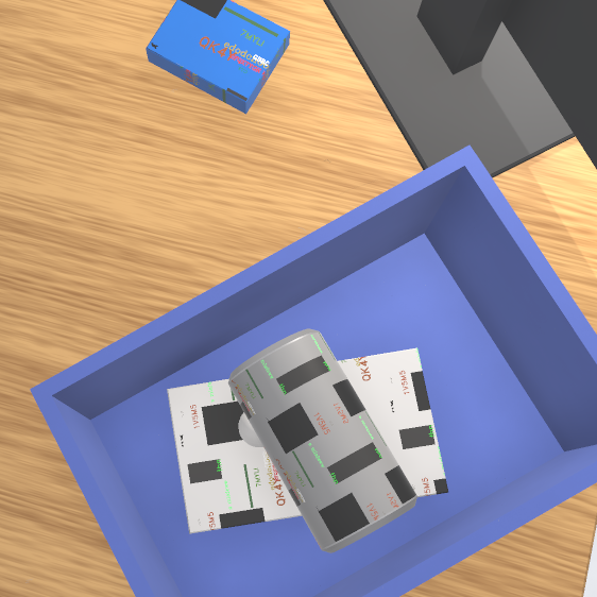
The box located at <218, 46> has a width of 9 cm.
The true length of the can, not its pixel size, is 12 cm.
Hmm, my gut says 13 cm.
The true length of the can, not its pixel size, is 12 cm.
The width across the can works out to 6 cm.
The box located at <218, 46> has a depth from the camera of 87 cm.
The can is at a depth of 67 cm.
